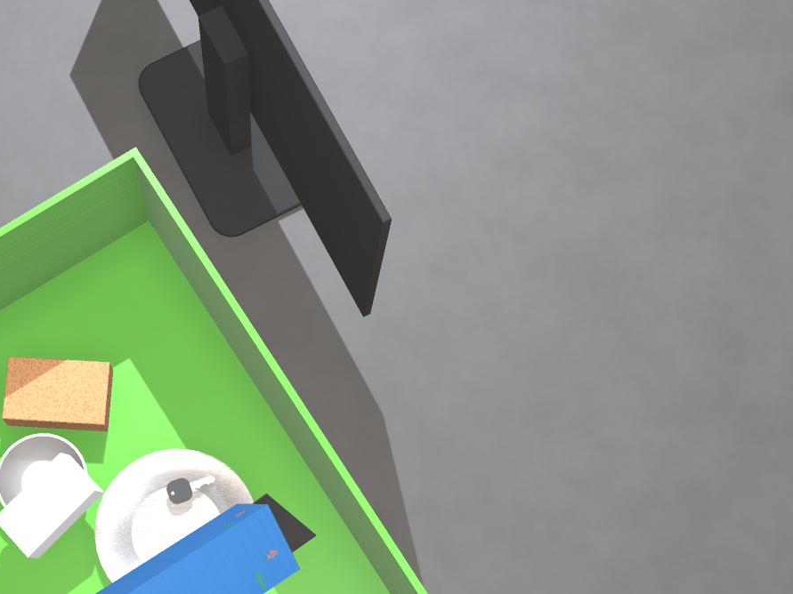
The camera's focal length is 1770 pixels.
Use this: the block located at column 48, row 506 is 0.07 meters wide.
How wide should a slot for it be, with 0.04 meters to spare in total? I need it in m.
0.11 meters.
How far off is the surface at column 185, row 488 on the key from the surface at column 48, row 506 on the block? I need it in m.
0.17 meters.
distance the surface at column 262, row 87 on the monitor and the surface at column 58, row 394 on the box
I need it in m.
0.46 meters.
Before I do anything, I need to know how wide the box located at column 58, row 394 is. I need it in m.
0.08 meters.
